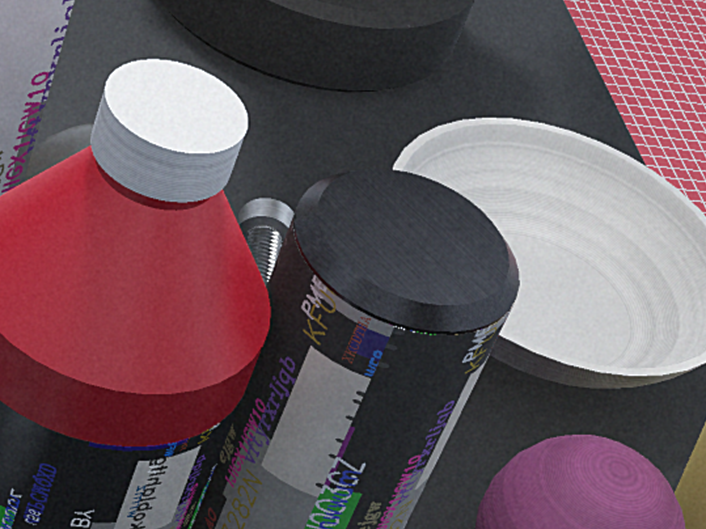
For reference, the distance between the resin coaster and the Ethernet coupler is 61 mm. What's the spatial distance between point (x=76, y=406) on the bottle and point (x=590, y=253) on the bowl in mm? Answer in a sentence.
The Euclidean distance from point (x=76, y=406) on the bottle to point (x=590, y=253) on the bowl measures 304 mm.
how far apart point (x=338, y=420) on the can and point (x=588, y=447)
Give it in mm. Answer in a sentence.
From point (x=338, y=420) on the can to point (x=588, y=447) it is 110 mm.
